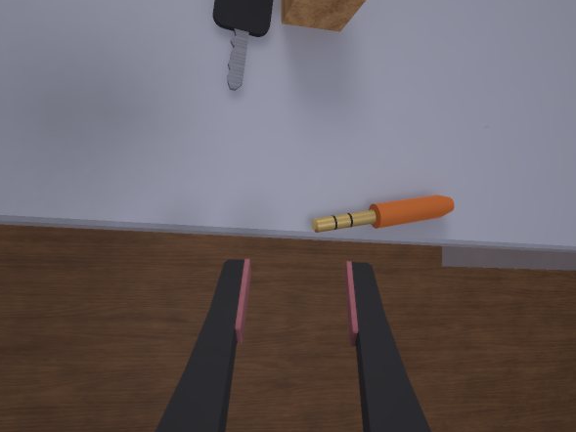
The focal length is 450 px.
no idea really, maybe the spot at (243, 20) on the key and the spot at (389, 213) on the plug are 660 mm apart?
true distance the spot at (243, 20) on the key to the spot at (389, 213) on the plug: 107 mm
